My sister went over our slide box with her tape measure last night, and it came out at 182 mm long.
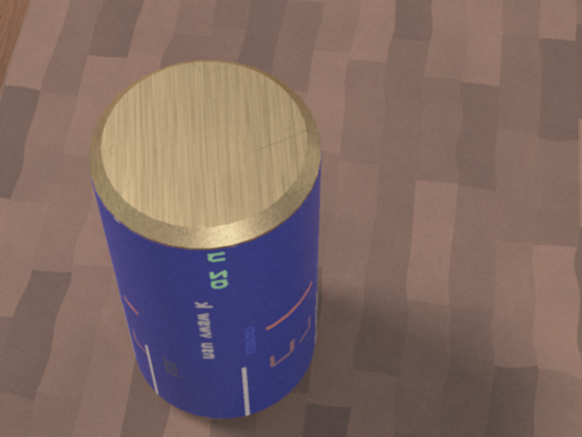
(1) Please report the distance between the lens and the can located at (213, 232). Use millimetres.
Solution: 322 mm
